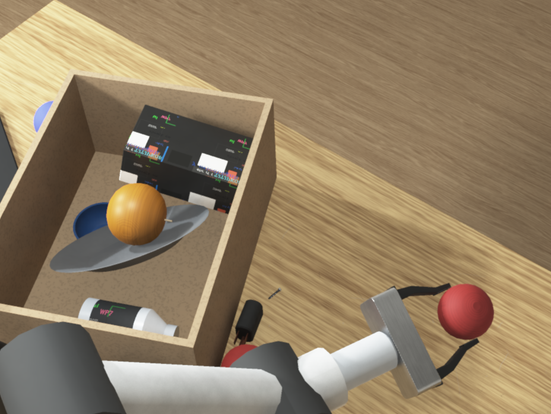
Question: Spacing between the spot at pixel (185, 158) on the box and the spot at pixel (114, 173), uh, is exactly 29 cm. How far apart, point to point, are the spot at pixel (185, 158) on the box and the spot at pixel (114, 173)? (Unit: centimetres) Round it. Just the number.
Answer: 29

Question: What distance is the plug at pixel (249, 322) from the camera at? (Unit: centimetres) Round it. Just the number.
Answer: 163

